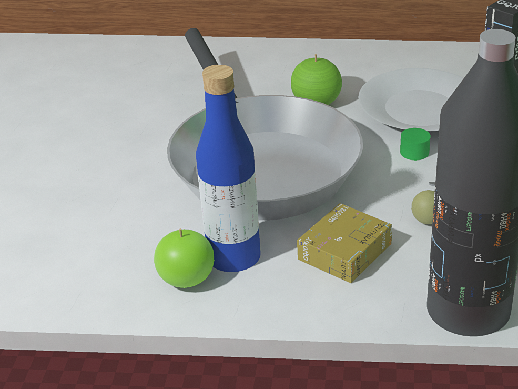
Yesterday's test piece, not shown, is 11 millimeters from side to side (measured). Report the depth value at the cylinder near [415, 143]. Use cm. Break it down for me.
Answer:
Actual span ≈ 3.7 cm
Endpoints: (400, 144), (429, 144)
Span in pixels = 429 - 400 = 29 px
Focal length ≈ 950 px
Distance from the camera = focal length × actual span / span in pixels = 950 × 3.7 / 29 = 121.2 cm
